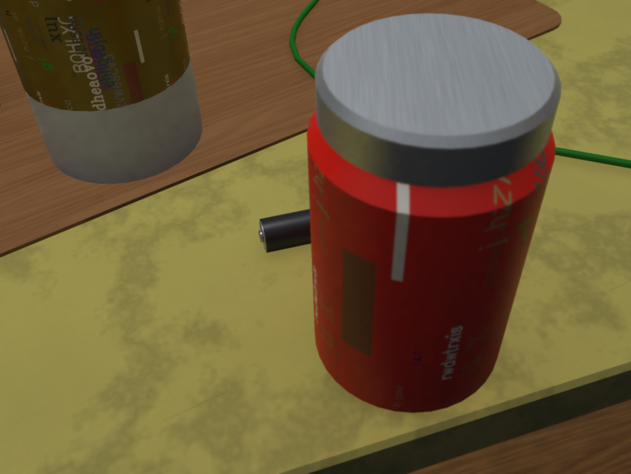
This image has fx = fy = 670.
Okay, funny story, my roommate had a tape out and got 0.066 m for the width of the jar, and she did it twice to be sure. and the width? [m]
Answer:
0.066
